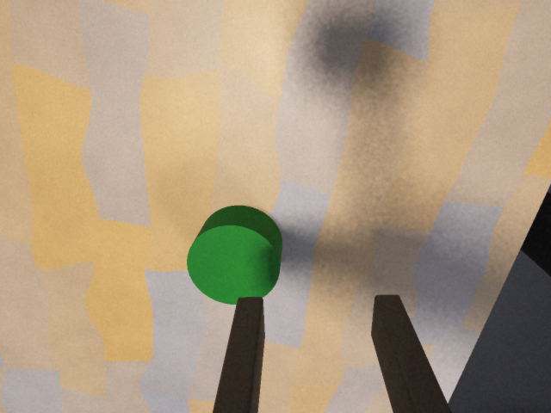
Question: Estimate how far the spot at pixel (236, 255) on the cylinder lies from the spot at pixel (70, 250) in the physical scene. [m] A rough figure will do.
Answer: 0.11

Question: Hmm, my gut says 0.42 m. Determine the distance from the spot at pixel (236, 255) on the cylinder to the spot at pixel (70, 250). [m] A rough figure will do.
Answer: 0.11

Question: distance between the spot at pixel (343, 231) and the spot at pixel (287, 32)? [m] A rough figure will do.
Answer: 0.11

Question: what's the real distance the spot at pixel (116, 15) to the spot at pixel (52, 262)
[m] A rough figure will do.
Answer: 0.15

